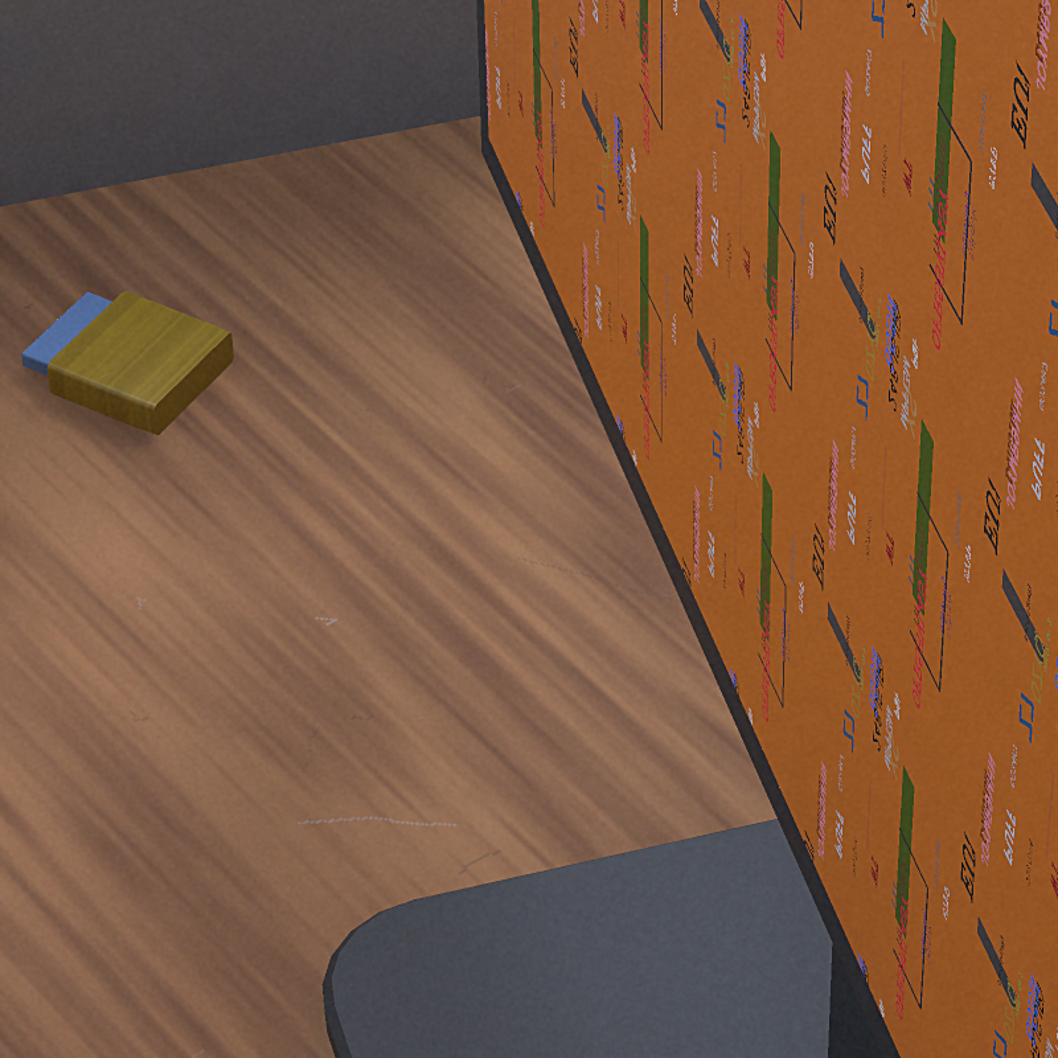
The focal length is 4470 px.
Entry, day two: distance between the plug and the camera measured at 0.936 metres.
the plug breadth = 0.037 metres
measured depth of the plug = 0.936 metres
